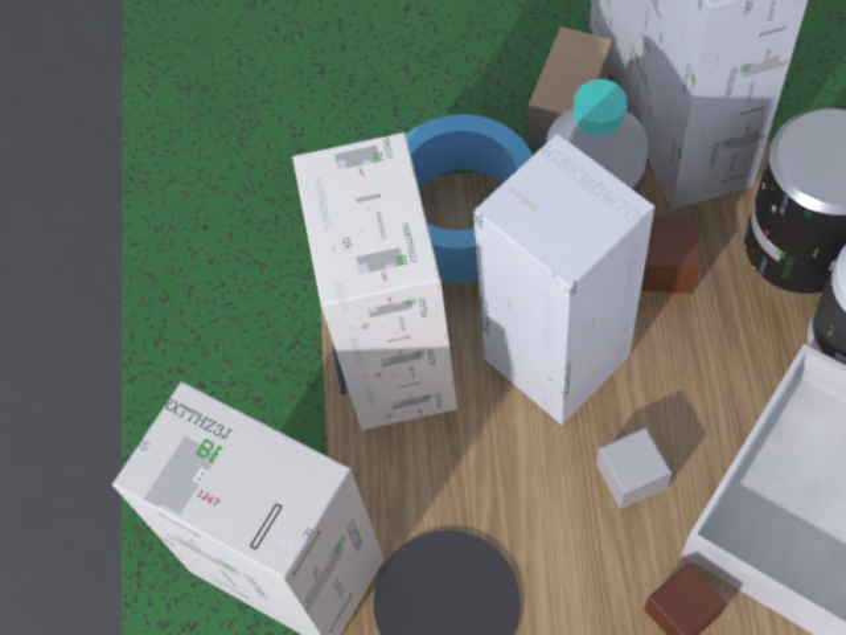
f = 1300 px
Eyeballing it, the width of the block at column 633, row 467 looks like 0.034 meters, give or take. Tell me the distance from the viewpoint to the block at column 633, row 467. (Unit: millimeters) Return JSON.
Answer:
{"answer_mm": 769}
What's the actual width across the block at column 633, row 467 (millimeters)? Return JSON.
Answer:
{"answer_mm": 36}
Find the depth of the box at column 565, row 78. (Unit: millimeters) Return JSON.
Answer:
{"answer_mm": 872}
